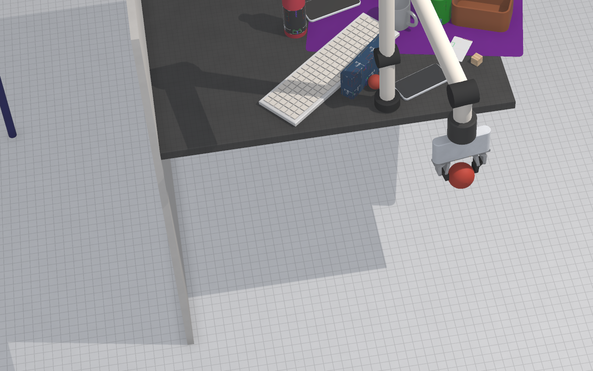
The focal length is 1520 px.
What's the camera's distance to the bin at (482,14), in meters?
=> roughly 4.16 m
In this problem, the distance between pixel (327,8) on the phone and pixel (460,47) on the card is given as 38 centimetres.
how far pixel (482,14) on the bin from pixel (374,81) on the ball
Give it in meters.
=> roughly 0.36 m
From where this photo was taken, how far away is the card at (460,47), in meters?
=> roughly 3.99 m
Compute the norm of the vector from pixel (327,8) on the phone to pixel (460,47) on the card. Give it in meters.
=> 0.38 m
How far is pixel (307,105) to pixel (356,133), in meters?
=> roughly 1.08 m
